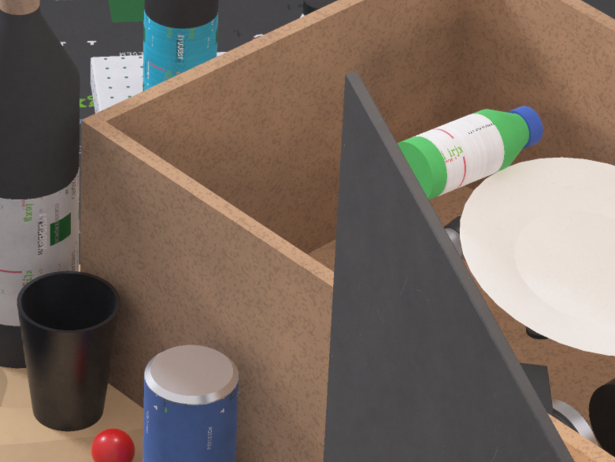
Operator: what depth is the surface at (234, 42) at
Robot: 4.49 meters
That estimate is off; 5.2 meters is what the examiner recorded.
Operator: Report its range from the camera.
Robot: 5.2 meters
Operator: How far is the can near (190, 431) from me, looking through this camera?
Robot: 2.92 meters
